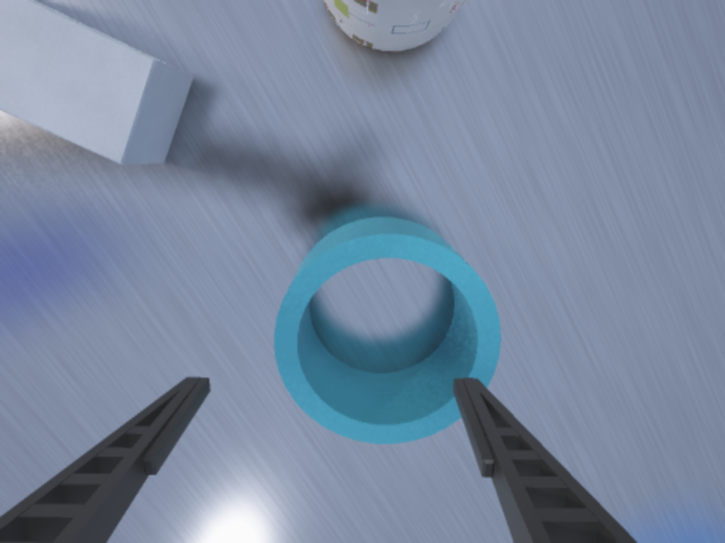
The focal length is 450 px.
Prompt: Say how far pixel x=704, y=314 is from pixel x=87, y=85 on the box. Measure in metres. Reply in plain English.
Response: The distance is about 0.307 m.

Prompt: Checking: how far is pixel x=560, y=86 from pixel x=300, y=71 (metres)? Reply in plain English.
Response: Straight line: 0.12 m.

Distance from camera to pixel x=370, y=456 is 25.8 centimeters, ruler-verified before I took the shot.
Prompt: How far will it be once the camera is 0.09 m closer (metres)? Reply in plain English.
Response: It works out to 0.168 m.

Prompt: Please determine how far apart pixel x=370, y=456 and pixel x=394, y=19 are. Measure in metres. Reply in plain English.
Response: Straight line: 0.22 m.

